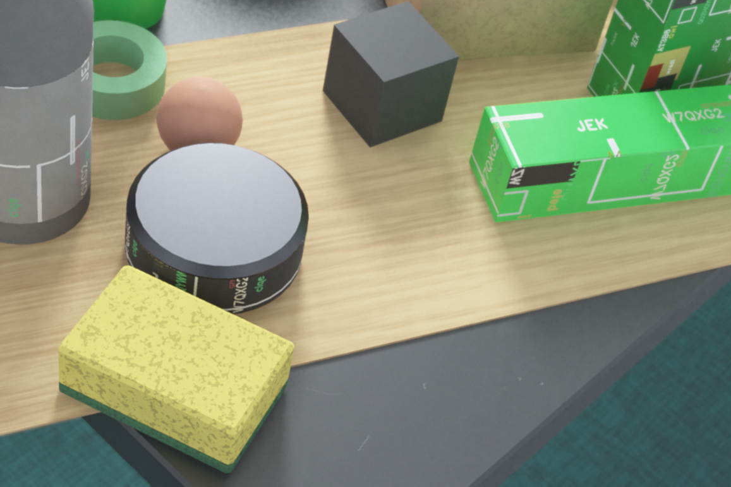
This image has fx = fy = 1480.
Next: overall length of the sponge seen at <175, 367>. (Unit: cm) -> 9.1 centimeters
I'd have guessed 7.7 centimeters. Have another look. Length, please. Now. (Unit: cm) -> 9.1 centimeters
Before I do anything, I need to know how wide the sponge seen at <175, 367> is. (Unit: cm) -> 6.2 centimeters
